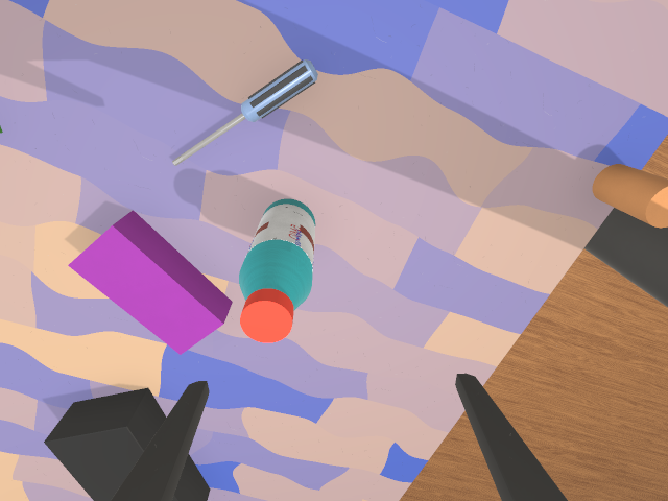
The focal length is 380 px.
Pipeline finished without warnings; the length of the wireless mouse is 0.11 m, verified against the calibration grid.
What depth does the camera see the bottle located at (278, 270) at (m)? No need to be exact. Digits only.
0.23
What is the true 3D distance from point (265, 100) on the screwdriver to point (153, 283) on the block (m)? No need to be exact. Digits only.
0.18
